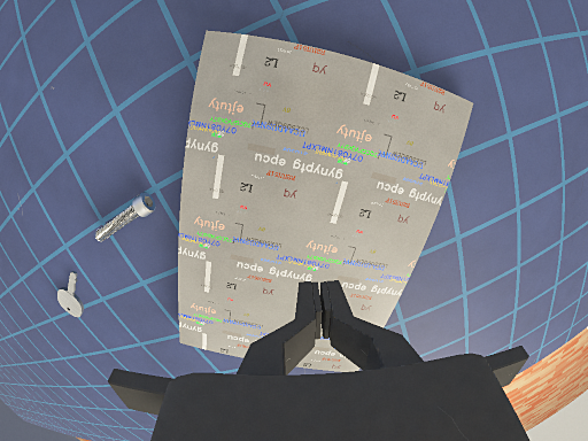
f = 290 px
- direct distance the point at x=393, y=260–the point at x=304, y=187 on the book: 6.3 centimeters
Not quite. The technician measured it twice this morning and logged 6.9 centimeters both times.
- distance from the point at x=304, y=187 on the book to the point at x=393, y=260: 6.9 centimeters
